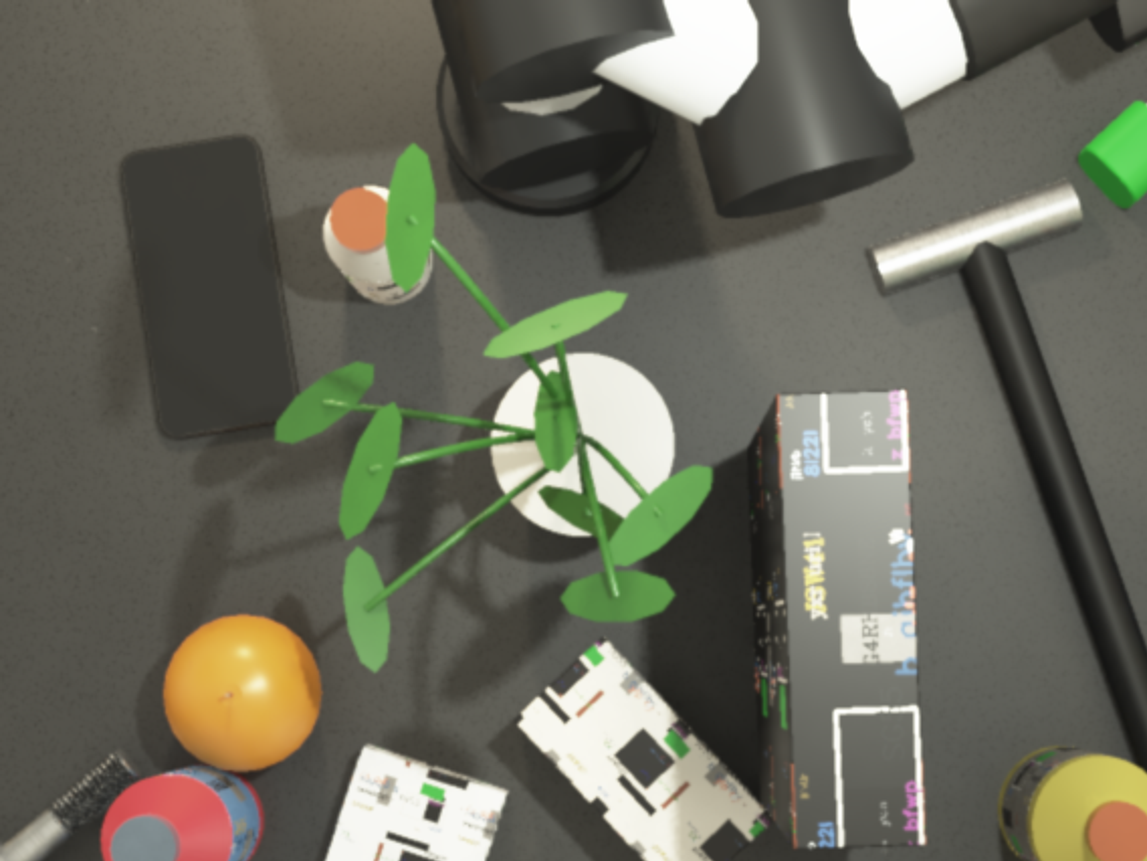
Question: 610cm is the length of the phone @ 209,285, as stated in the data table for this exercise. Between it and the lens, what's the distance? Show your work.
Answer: 610cm can't be right, so I'll go by the picture.
Actual size ≈ 15.5 cm
Opposite edges: (188, 141), (232, 429)
Size in the image = √((232 − 188)² + (429 − 141)²) = 291 px
Focal length ≈ 2440 px
Depth = focal length × actual size / size in the image = 2440 × 15.5 / 291 = 130.0 cm
